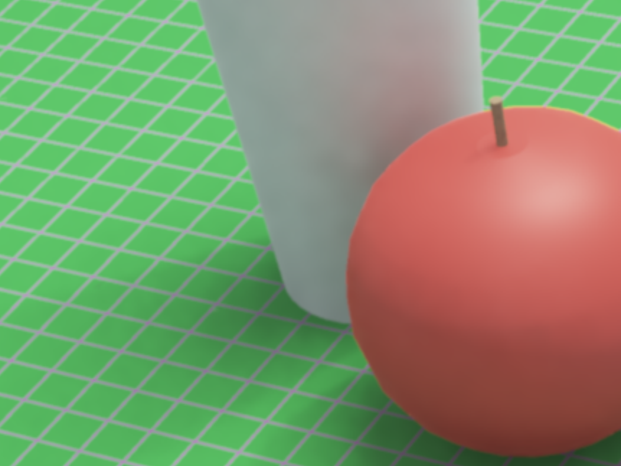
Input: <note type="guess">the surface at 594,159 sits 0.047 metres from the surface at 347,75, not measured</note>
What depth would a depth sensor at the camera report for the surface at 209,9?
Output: About 0.783 metres.
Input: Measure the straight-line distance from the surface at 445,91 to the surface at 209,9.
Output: Approximately 0.052 metres.
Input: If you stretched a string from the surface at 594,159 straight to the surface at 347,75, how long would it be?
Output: Roughly 0.06 metres in a straight line.
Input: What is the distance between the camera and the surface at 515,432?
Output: The camera is 0.745 metres from the surface at 515,432.
